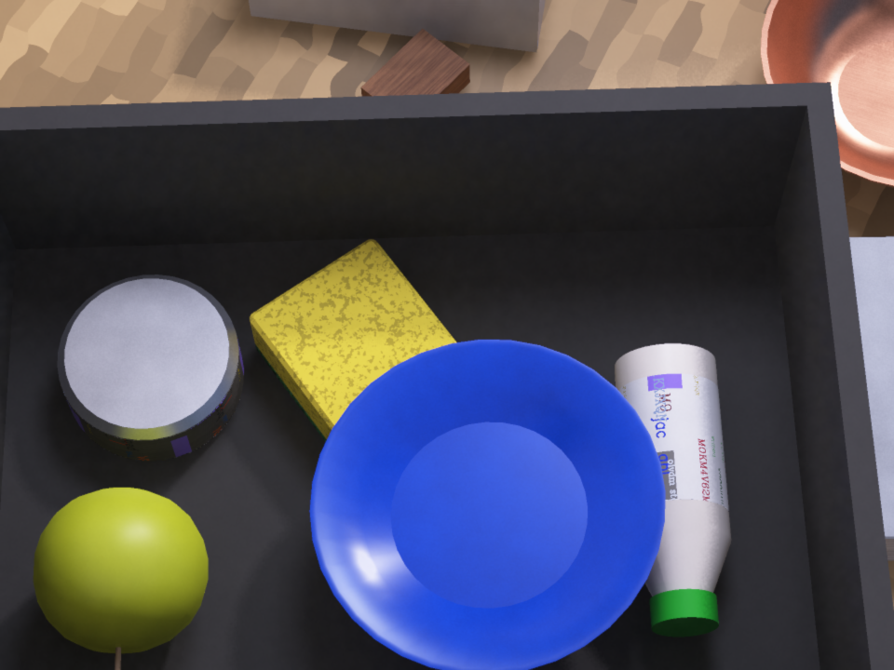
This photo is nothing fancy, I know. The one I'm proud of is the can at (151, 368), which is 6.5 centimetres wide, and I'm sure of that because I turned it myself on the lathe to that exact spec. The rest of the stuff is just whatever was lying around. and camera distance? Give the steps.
Real size = 6.5 cm (as stated)
Edge pixels: (67, 401), (235, 334)
Size in pixels = sqrt((235 - 67)^2 + (401 - 334)^2) = 181 px
Focal length: about 2180 px
Distance from the camera = focal length * real size / size in pixels = 2180 * 6.5 / 181 = 78.3 cm
